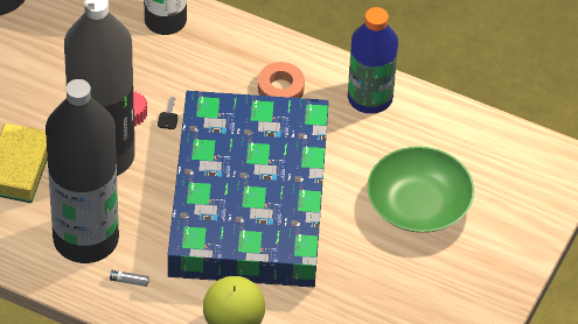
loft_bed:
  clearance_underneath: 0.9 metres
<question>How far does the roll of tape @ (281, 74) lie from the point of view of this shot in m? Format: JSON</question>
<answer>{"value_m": 3.94}</answer>
